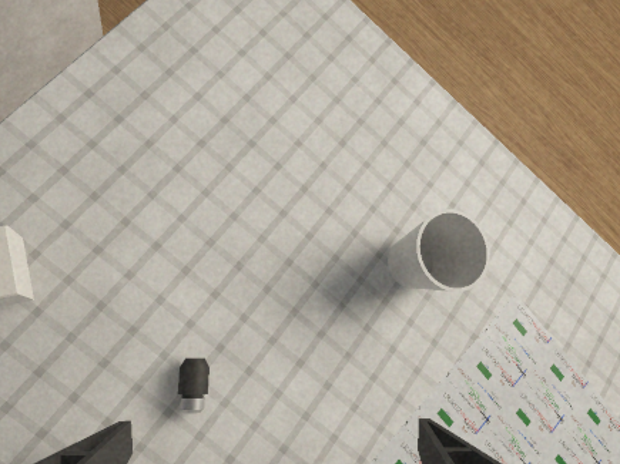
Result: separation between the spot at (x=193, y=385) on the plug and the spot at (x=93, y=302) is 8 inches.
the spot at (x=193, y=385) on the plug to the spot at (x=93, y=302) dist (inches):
8
